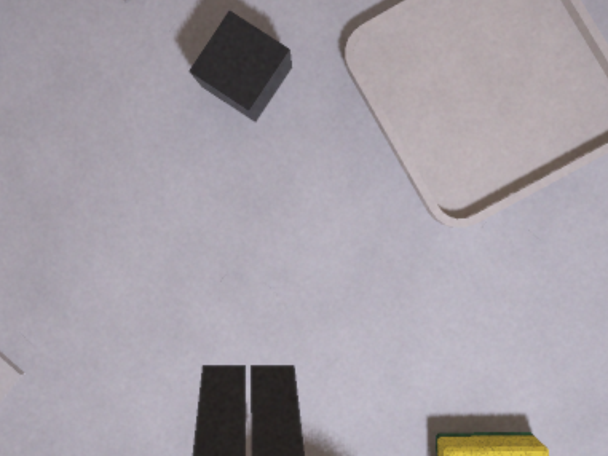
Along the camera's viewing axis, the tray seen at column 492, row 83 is 15.5 inches out.
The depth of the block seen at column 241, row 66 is 14 inches.
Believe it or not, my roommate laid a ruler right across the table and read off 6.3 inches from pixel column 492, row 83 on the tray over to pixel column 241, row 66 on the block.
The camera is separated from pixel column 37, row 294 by 15.9 inches.
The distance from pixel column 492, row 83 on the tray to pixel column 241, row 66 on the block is 6.3 inches.
